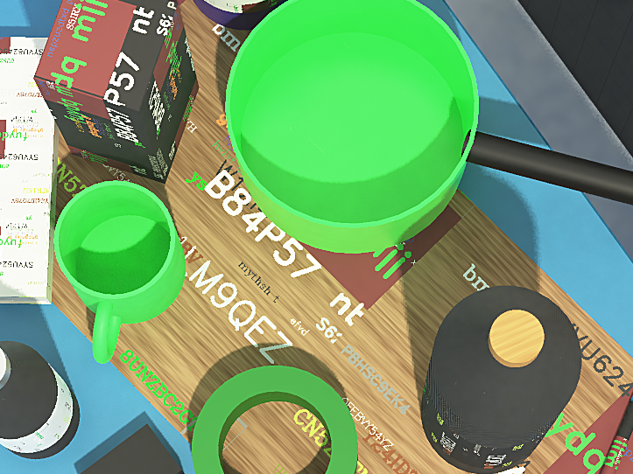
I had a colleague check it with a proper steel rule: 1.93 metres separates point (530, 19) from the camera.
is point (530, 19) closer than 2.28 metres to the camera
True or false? True.
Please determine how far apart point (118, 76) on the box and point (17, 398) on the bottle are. Approximately 0.16 metres.
